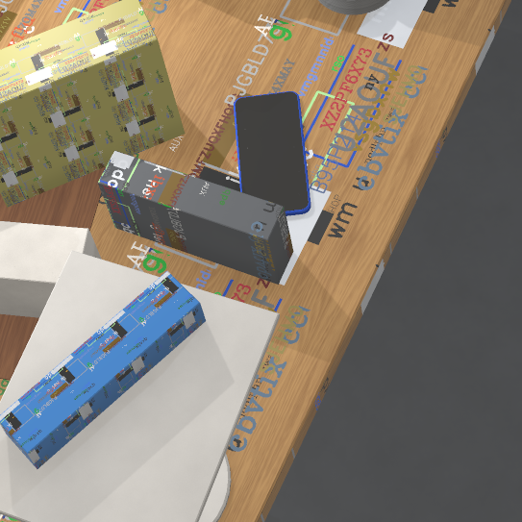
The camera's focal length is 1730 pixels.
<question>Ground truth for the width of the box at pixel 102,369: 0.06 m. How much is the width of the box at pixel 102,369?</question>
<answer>0.06 m</answer>
